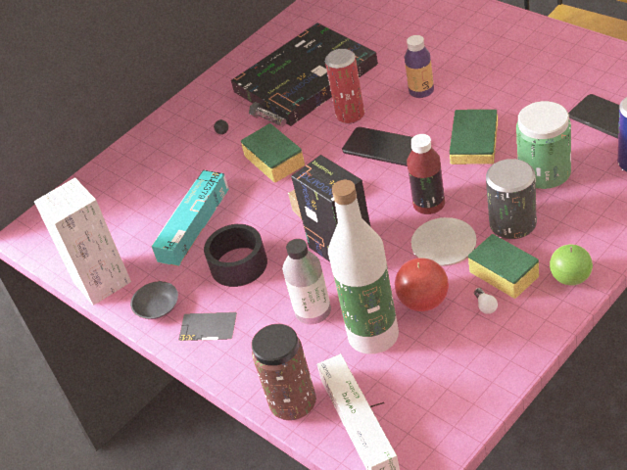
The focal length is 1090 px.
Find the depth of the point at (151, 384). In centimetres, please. 242 cm
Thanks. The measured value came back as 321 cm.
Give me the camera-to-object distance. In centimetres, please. 321 cm
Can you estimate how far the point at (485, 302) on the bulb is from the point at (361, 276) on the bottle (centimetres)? 30 cm
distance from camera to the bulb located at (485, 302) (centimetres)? 211 cm
